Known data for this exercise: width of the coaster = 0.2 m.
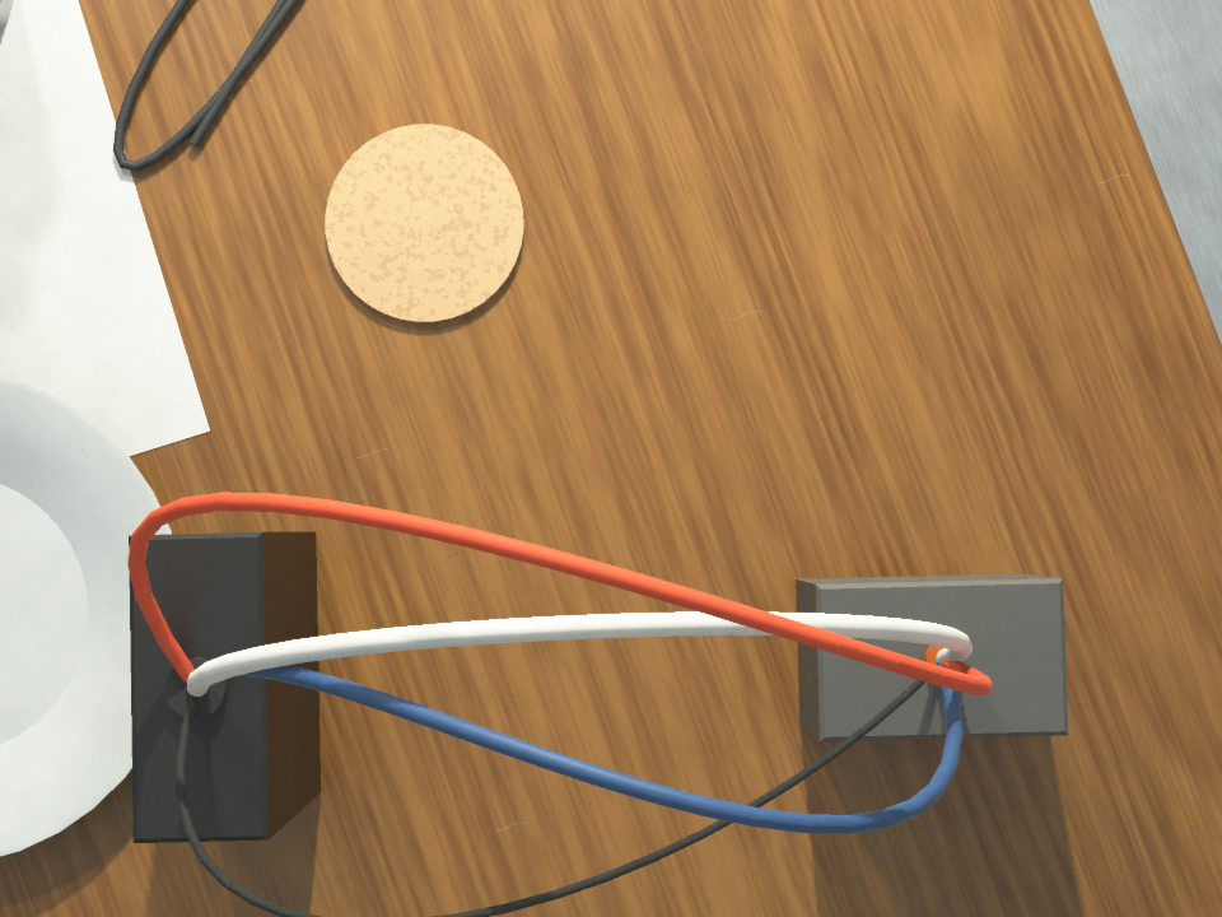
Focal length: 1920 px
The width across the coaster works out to 0.2 m.
